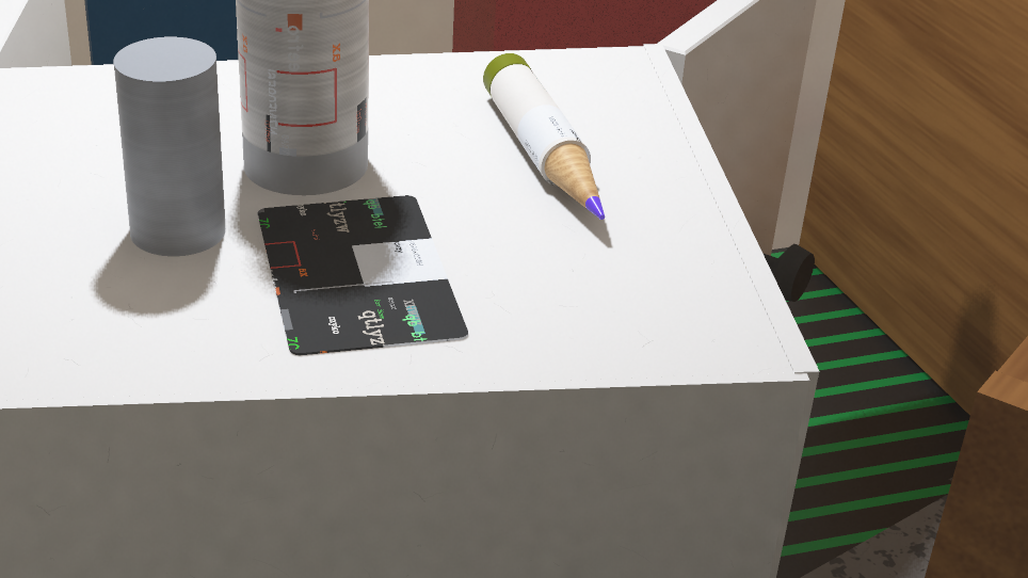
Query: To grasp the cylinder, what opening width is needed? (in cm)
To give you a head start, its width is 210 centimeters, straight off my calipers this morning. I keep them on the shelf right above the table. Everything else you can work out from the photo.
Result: About 3.1 centimeters, going by the photo. Is 210 centimeters a typo?
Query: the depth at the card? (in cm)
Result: Around 52 centimeters.
